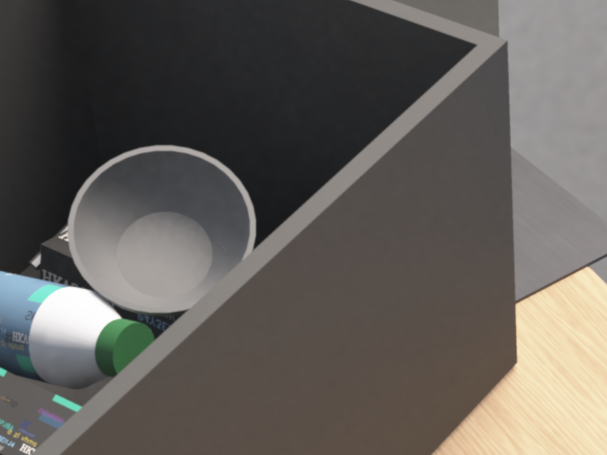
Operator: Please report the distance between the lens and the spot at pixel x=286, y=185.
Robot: The depth is 1.44 m.
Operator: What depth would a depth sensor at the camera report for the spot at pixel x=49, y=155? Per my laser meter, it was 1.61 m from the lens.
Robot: The camera is 1.61 m from the spot at pixel x=49, y=155.
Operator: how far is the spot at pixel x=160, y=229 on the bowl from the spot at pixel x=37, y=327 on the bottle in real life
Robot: Straight line: 0.11 m.
